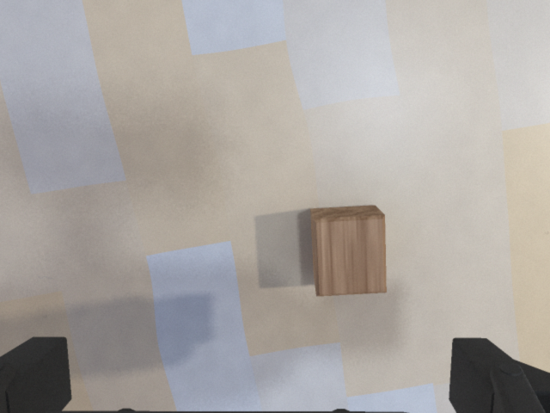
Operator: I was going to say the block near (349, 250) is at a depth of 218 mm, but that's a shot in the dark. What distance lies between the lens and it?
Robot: About 176 mm from the camera.
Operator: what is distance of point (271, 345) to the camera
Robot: The camera is 210 mm from point (271, 345).
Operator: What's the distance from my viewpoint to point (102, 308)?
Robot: The depth is 210 mm.
